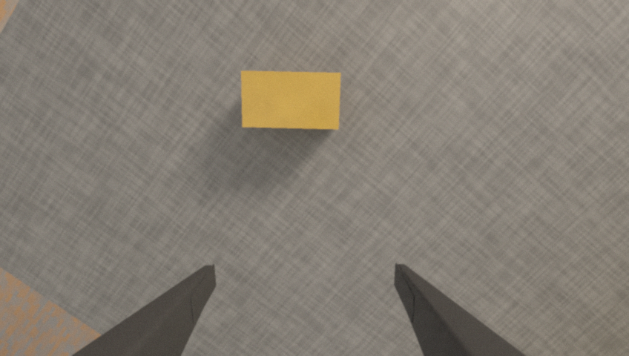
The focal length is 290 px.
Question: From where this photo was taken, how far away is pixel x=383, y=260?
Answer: 11.8 in

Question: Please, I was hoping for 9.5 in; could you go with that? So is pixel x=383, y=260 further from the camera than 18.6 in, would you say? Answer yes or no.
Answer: no

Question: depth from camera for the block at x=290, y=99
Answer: 8.7 in

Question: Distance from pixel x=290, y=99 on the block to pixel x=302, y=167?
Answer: 3.1 in

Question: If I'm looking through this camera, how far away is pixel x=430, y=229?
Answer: 11.5 in

